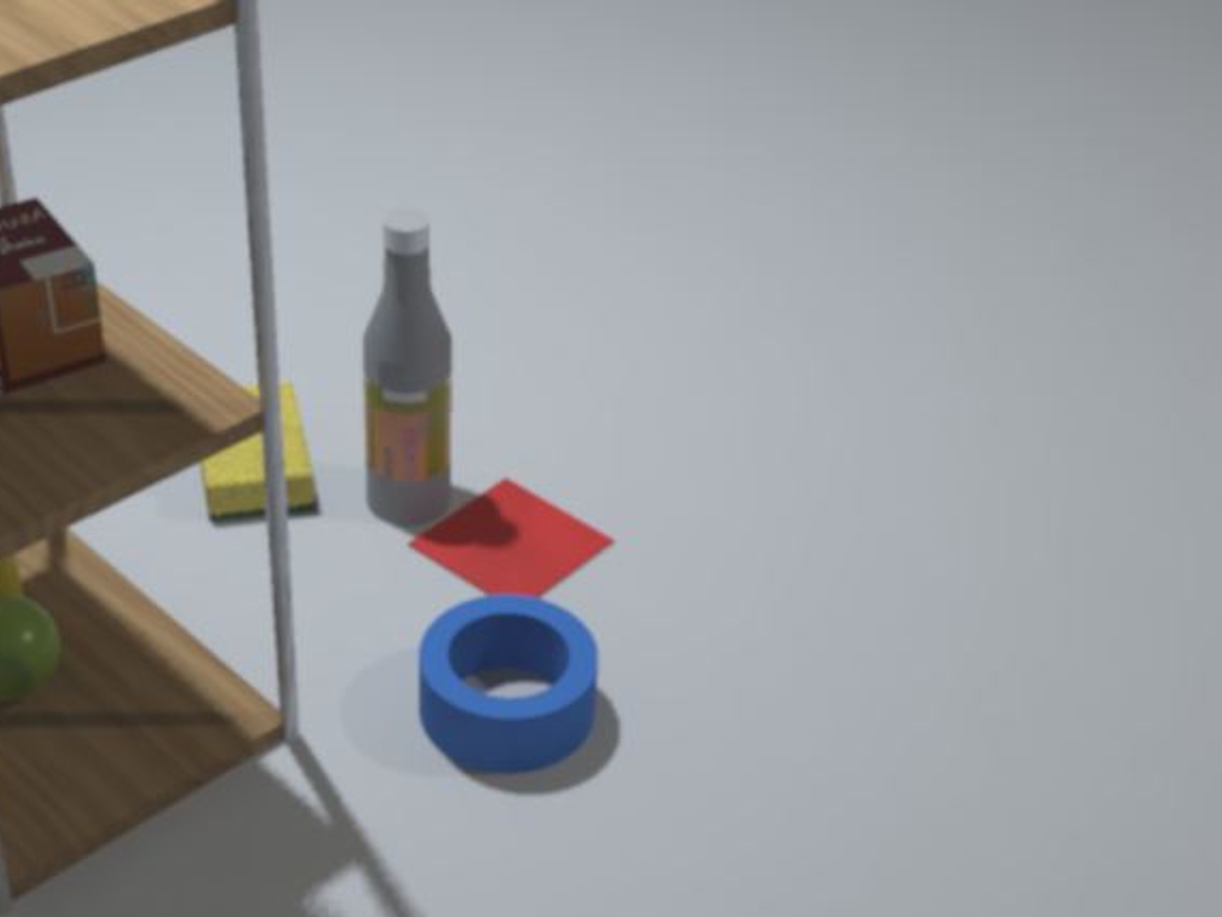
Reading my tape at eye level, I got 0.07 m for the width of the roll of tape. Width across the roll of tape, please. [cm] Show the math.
Real span ≈ 7.0 cm (from the question)
Answer: 7.0 cm
